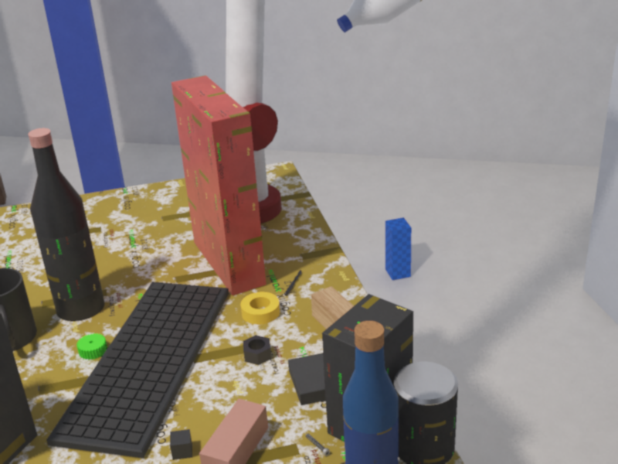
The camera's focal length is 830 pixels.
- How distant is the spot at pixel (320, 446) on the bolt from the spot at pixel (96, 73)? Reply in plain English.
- Approximately 1928 millimetres.
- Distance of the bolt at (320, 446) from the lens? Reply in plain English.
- Looks like 1020 millimetres.
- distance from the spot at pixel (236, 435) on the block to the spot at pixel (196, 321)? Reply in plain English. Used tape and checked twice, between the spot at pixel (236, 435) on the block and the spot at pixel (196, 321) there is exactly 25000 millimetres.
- About 275 millimetres, going by the photo. Is 25000 millimetres a typo?
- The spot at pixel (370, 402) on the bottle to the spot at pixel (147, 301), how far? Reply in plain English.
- About 529 millimetres apart.
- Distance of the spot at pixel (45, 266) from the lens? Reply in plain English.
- The depth is 1249 millimetres.
